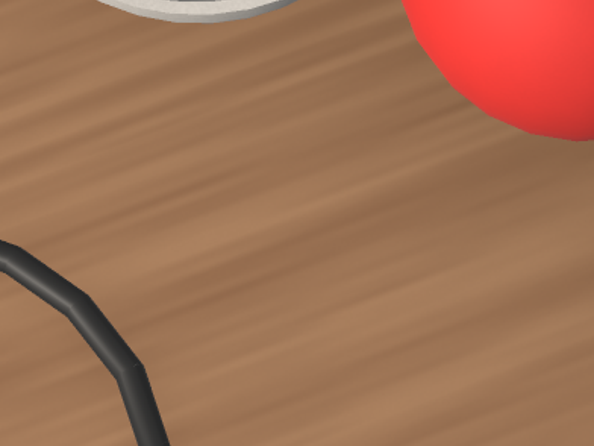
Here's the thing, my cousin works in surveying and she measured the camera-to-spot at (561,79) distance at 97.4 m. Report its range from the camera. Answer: Roughly 97.4 cm. The 97.4 m figure must have the wrong number or unit.
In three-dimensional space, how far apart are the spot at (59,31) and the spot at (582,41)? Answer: That's roughly 13.3 cm.
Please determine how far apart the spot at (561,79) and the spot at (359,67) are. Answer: My estimate is 7.3 cm.
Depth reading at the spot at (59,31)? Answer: 103.8 cm.
